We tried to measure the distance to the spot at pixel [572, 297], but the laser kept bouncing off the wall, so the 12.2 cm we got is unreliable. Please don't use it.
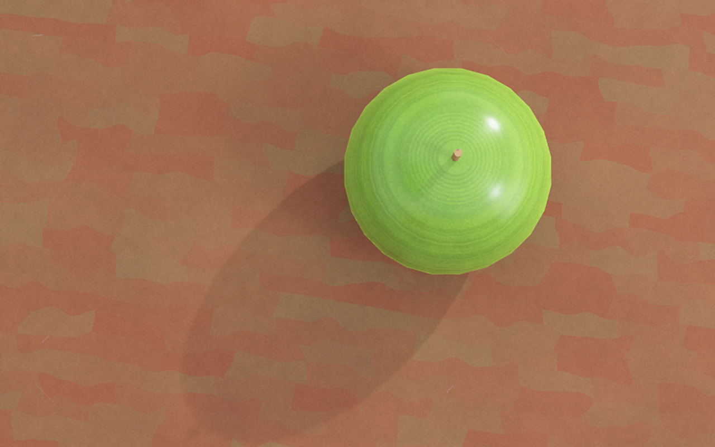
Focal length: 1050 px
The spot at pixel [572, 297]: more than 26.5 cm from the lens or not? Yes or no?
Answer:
yes
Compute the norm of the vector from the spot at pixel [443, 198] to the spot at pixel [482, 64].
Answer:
9.1 cm
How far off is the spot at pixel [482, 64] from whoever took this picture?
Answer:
40.9 cm
